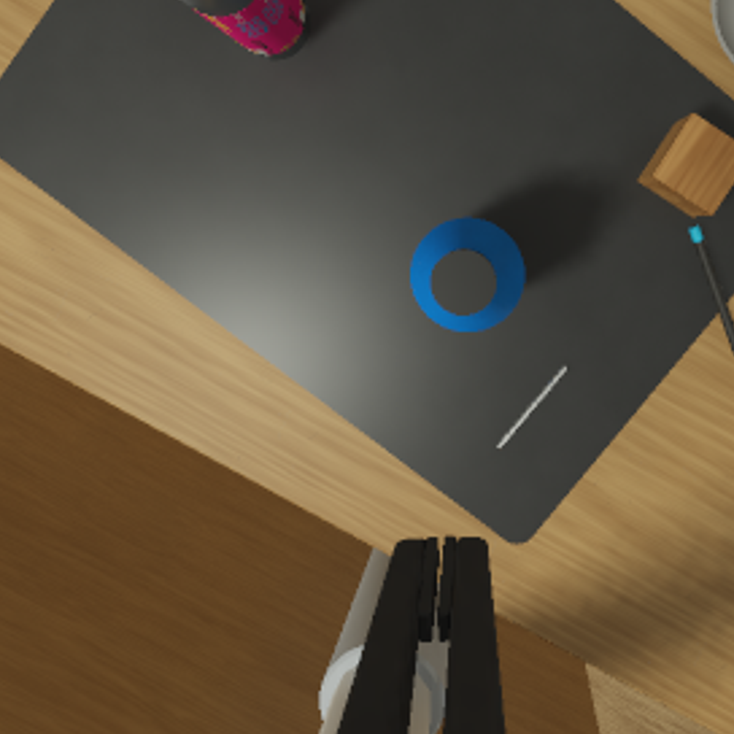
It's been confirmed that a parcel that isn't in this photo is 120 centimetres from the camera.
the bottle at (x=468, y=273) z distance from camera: 30 centimetres
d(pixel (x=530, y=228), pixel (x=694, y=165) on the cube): 11.5 centimetres
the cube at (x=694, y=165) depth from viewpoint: 37.5 centimetres
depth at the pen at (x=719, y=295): 42.2 centimetres
